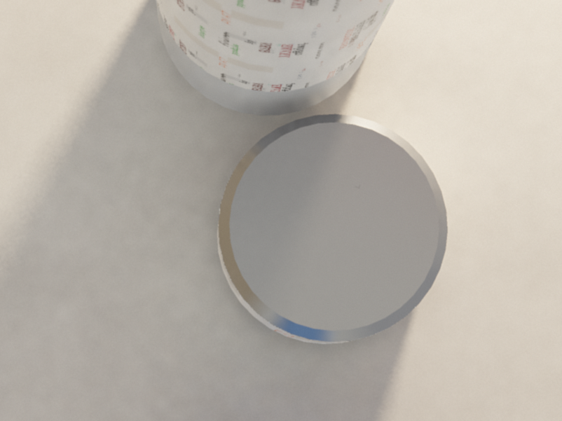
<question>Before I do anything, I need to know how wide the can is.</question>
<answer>Approx. 8 cm</answer>
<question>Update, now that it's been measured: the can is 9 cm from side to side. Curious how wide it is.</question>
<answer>9 cm</answer>
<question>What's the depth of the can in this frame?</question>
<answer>Approx. 46 cm</answer>
